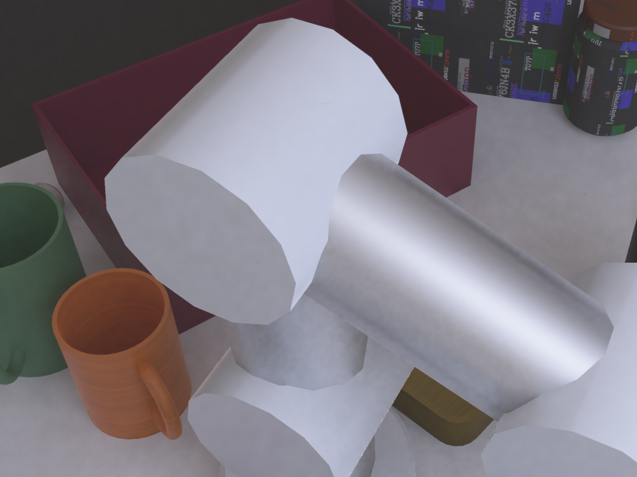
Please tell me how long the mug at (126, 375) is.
about 11.6 cm
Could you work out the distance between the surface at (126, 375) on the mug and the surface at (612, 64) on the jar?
about 46.5 cm
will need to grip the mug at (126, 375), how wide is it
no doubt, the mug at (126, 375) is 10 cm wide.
10 cm
